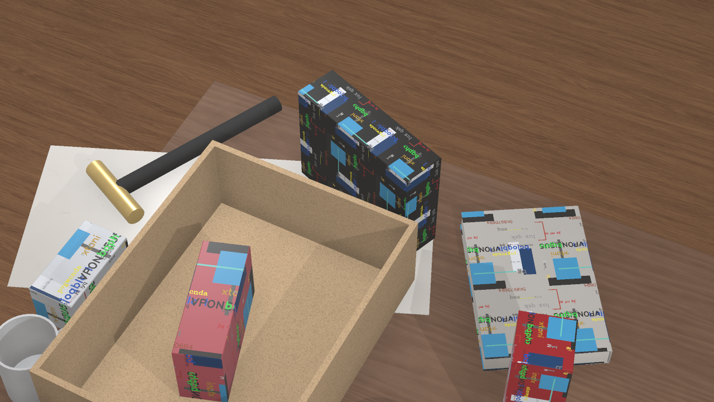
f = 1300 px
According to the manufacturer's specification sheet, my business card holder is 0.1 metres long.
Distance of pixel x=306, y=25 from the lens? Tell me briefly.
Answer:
The camera is separated from pixel x=306, y=25 by 2.95 metres.
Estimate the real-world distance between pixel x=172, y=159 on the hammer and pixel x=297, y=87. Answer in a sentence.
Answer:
A straight line from pixel x=172, y=159 on the hammer to pixel x=297, y=87 would be 1.04 metres long.
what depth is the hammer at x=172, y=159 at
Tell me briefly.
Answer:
The depth of the hammer at x=172, y=159 is 1.82 metres.
